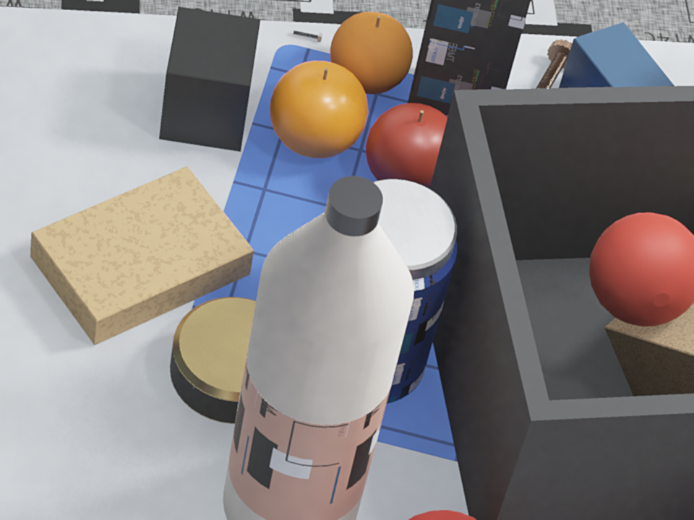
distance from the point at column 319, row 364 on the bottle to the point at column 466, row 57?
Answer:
0.4 meters
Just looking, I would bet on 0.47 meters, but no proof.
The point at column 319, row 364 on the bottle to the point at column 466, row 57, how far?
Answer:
0.4 meters
